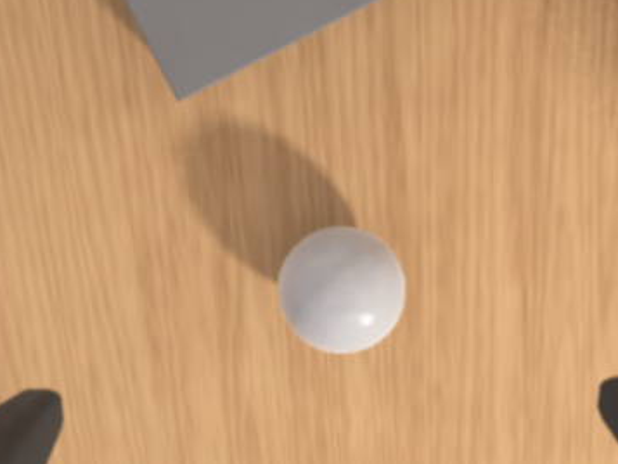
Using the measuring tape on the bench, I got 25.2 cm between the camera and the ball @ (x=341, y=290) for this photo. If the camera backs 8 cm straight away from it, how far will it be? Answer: It works out to 33.2 cm.
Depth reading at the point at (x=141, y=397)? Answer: The camera is 30.5 cm from the point at (x=141, y=397).
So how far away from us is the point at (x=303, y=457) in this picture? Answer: The camera is 31.5 cm from the point at (x=303, y=457).
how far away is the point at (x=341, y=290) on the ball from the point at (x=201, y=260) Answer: It comes to 6.3 cm.
